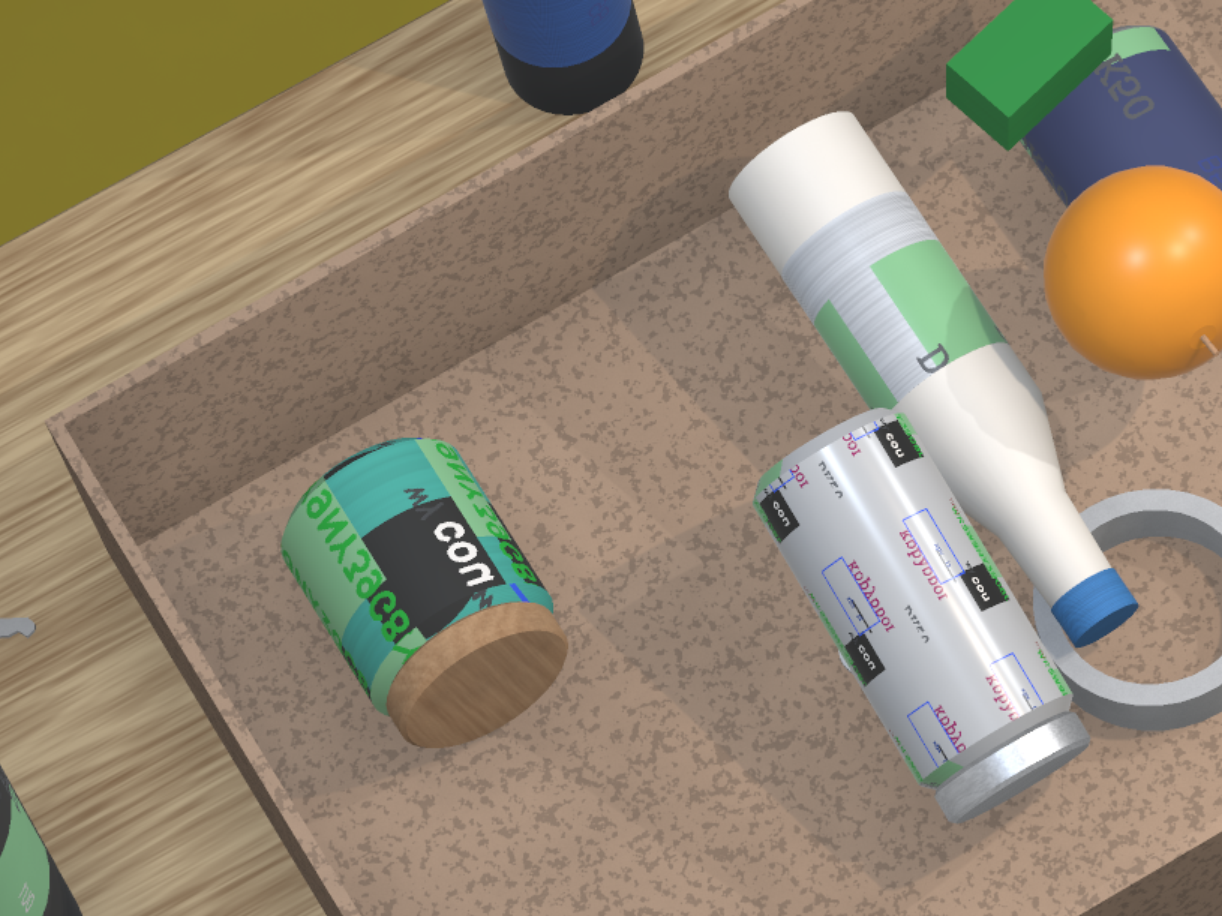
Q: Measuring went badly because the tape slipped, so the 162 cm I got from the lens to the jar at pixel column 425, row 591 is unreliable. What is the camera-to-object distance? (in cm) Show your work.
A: Actual size ≈ 12.2 cm
Opposite edges: (343, 462), (506, 721)
Size in the image = √((506 - 343)² + (721 - 462)²) = 306 px
Focal length ≈ 6440 px
Depth = focal length · actual size / size in the image = 6440 · 12.2 / 306 = 256.8 cm
